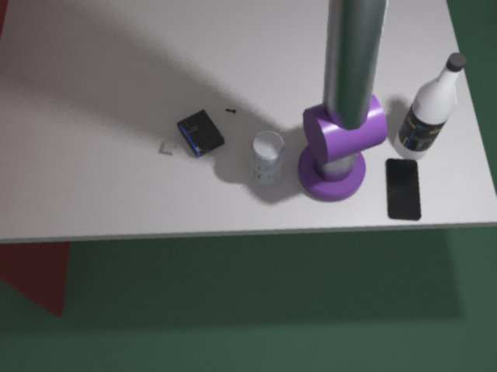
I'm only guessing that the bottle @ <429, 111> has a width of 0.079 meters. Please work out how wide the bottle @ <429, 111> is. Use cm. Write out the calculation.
Distance from the camera ≈ 104.2 cm
Edge pixels: (415, 97), (449, 114)
Apparent size = √((449 - 415)² + (114 - 97)²) = 38 px
Focal length ≈ 540 px
True size = distance from the camera × apparent size / focal length = 104.2 × 38 / 540 = 7.3 cm
